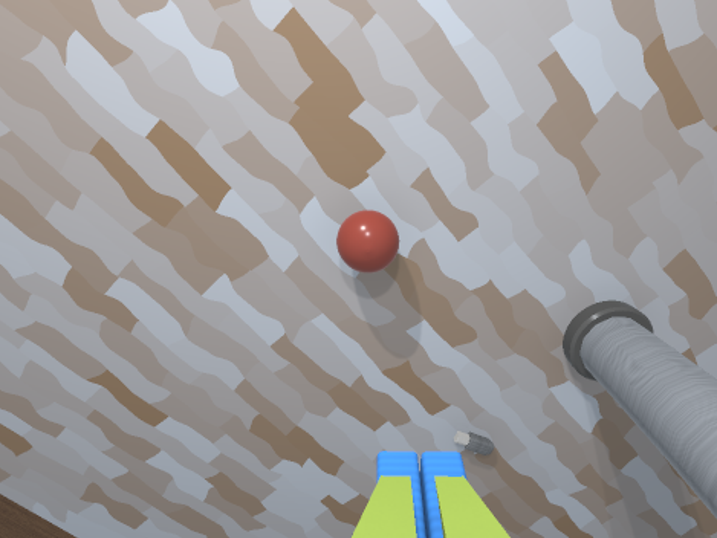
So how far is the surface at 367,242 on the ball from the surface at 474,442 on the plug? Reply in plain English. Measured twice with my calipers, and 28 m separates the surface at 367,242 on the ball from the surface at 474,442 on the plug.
28 m can't be right. It looks like about 28.2 cm.
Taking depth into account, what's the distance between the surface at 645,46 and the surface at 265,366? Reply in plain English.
Straight line: 46.8 cm.
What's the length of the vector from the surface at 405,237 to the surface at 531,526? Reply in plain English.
~43.7 cm
